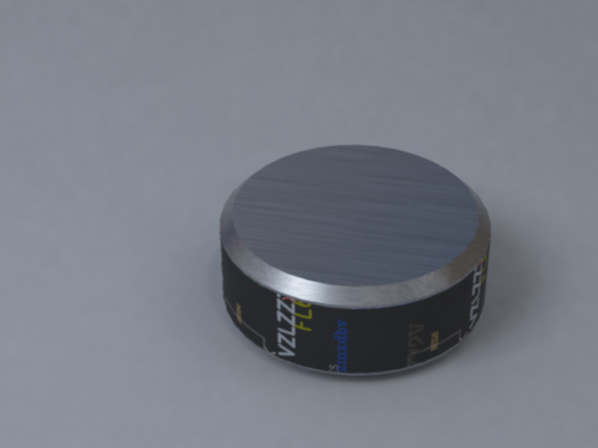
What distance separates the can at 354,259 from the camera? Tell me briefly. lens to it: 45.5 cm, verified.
The distance from the camera to the can at 354,259 is 45.5 cm.
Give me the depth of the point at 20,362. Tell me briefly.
Measured from the camera, the point at 20,362 is 47.4 cm away.
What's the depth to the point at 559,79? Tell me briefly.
Relative to the camera, the point at 559,79 sits at a depth of 64.1 cm.
